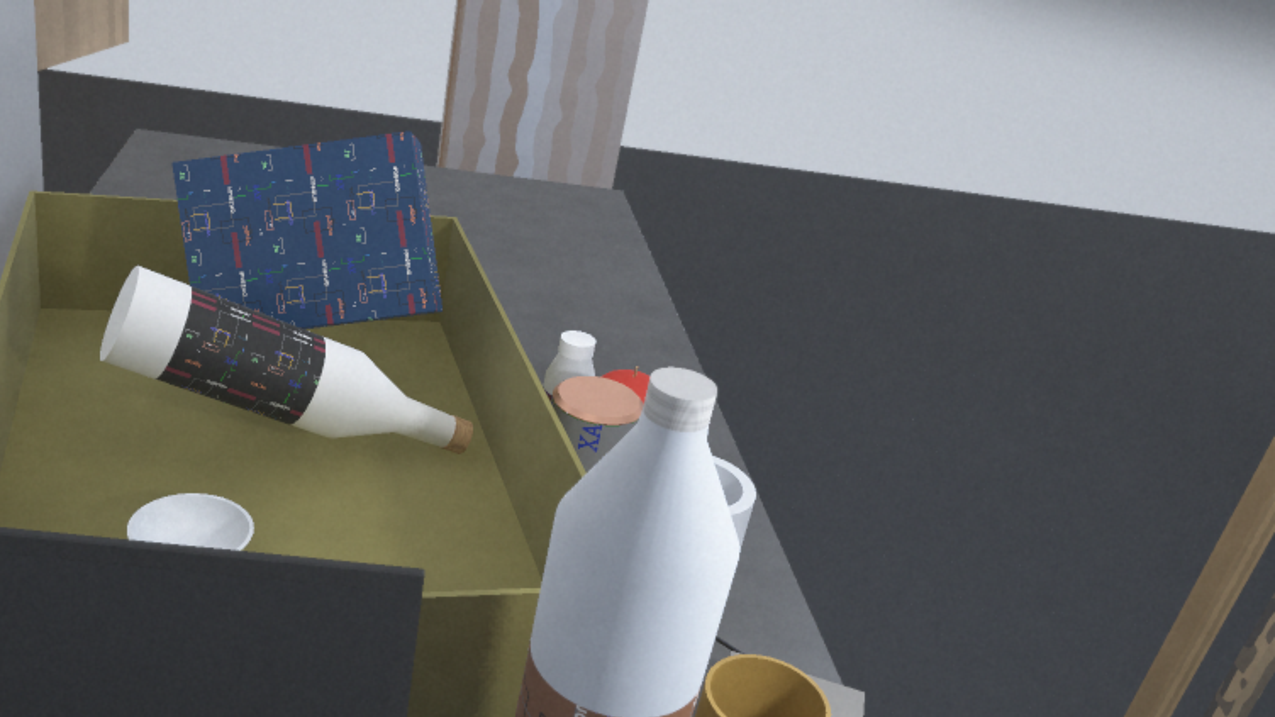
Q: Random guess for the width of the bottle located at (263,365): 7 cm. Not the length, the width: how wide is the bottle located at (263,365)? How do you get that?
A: Distance from the camera ≈ 91.0 cm
Edges: (276, 418), (306, 330)
Apparent size = √((306 - 276)² + (418 - 330)²) = 93 px
Focal length ≈ 1160 px
Actual size = distance from the camera · apparent size / focal length = 91.0 · 93 / 1160 = 7.3 cm
